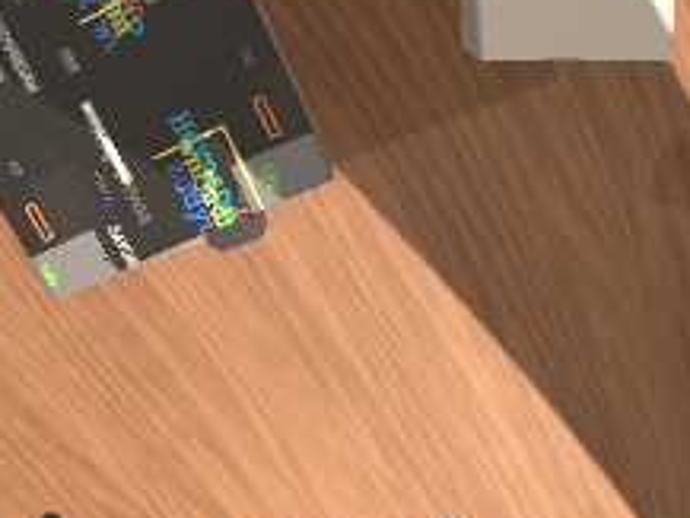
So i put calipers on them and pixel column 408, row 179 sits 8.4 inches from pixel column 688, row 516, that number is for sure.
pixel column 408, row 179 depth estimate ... 10.4 inches
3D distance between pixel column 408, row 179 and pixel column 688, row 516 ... 8.4 inches
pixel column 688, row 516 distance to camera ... 13.6 inches
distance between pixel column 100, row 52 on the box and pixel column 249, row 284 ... 4.5 inches
